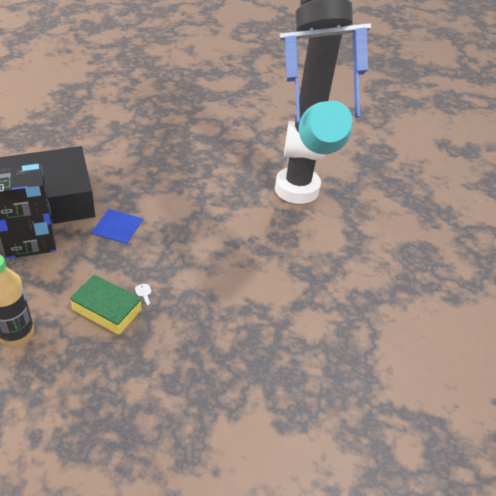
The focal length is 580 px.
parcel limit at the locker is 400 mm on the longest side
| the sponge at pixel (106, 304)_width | 72 mm |
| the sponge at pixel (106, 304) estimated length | 109 mm |
